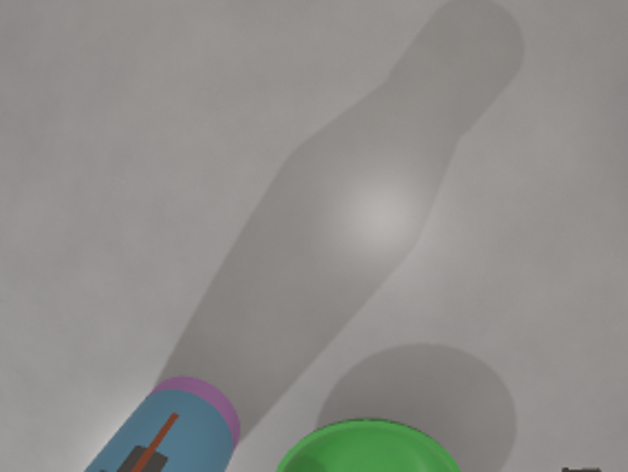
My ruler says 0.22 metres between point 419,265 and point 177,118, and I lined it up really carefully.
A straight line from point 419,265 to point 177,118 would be 0.22 metres long.
